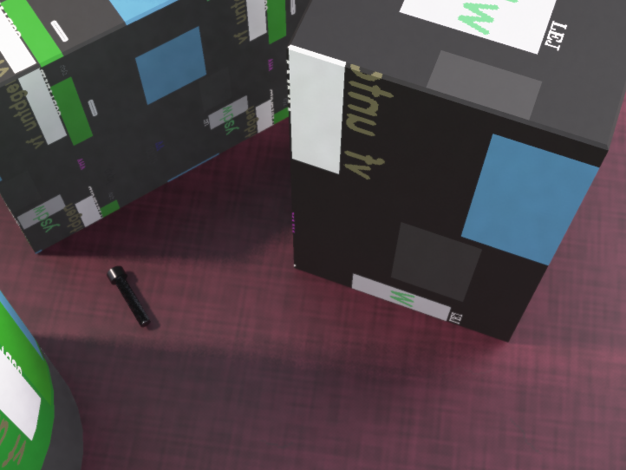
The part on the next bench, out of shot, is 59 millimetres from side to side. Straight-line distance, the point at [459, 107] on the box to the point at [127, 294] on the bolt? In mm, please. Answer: 153 millimetres
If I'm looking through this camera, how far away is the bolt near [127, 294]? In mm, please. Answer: 333 millimetres
